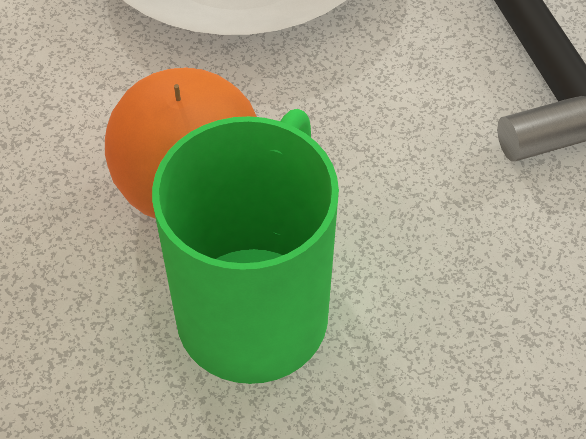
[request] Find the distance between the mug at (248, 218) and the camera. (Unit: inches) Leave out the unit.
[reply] 20.1
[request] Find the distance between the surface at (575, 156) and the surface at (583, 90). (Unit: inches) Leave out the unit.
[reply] 1.5
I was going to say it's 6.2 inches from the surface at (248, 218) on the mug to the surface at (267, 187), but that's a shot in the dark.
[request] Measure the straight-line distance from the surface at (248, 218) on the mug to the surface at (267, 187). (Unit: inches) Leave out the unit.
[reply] 1.2
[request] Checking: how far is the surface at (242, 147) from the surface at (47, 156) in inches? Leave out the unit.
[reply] 6.5
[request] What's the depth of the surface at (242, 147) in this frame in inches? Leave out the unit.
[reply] 18.1
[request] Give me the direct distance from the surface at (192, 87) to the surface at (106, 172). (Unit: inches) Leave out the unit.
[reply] 3.7
